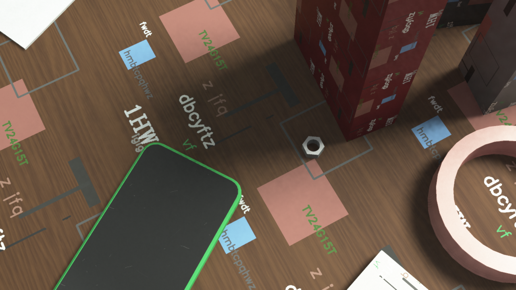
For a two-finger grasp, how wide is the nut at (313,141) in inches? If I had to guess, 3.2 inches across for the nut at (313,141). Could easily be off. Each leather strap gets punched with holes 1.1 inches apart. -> 0.6 inches or so.
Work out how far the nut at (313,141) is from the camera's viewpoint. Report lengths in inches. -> About 18.4 inches from the camera.
